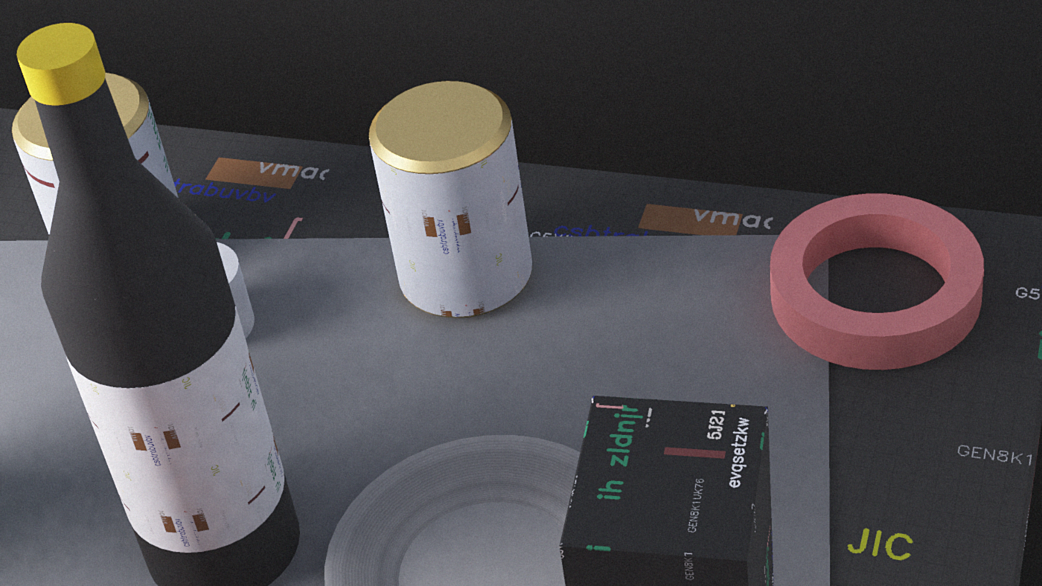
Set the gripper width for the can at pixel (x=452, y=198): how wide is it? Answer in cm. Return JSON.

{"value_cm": 7.2}

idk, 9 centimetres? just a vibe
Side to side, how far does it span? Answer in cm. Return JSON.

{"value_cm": 7.2}

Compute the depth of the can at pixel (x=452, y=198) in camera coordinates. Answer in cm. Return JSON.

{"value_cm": 98.4}

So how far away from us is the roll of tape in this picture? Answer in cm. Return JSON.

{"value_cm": 97.2}

